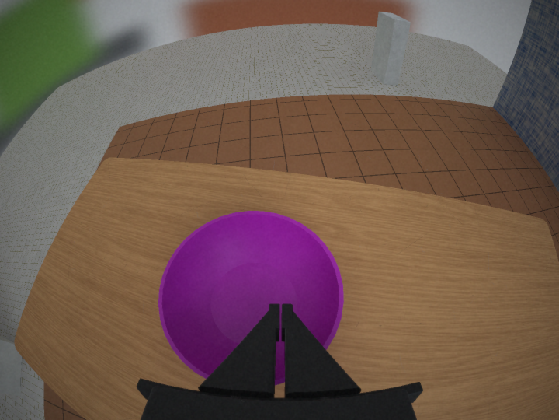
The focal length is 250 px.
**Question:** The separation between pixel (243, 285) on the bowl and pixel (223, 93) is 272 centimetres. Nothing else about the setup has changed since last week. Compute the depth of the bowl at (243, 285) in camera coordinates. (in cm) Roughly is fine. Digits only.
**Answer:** 24

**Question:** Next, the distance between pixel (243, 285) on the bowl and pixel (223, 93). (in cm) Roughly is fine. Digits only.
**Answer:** 272

